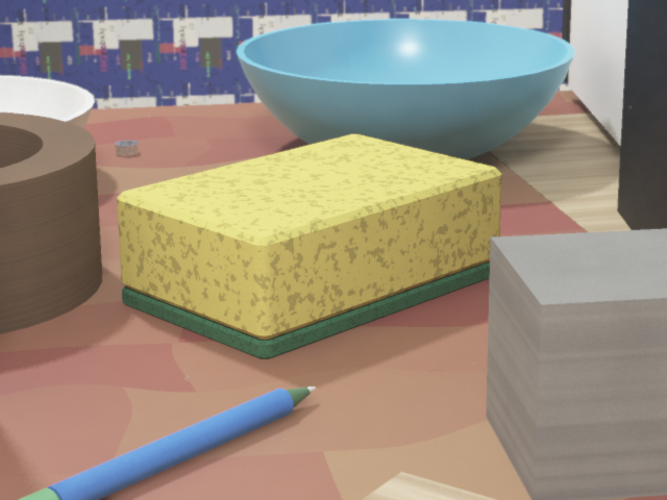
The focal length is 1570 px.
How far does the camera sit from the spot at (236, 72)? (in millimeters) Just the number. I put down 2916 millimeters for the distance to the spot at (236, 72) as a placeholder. 3640
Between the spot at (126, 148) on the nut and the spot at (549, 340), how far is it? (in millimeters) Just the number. 362
